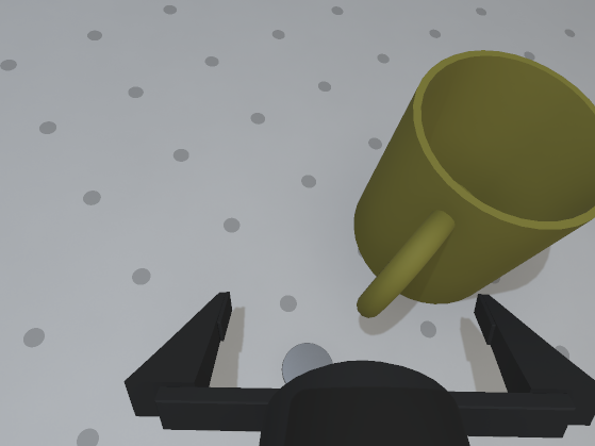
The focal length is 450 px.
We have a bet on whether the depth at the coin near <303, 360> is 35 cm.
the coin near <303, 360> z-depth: 20.2 cm
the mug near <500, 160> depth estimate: 22.4 cm
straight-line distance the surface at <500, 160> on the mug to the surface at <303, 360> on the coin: 13.7 cm
